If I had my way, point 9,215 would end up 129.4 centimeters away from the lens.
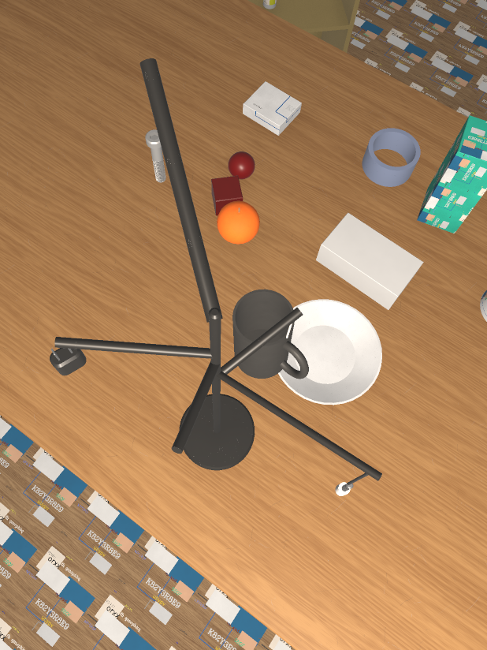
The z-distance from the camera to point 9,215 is 98.6 centimeters.
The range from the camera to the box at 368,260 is 91.8 centimeters.
